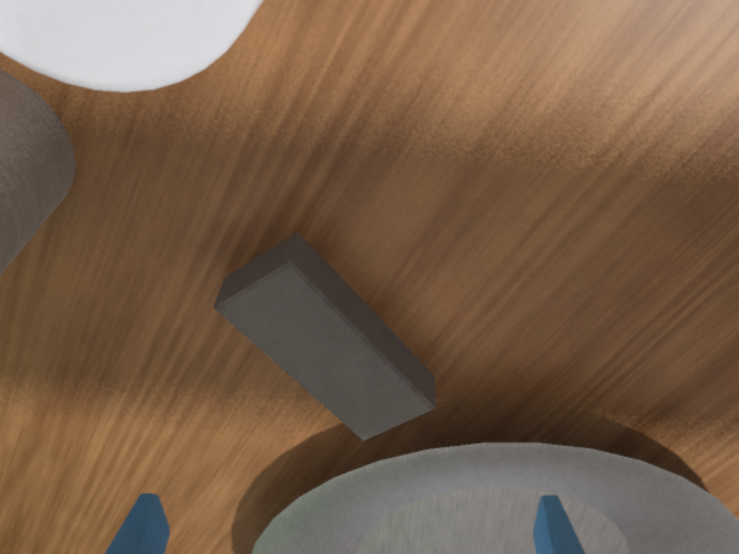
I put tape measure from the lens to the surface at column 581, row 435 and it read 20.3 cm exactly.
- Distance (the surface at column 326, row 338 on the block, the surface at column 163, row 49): 11.5 cm
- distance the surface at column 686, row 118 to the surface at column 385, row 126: 6.4 cm
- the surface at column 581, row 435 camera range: 20.3 cm
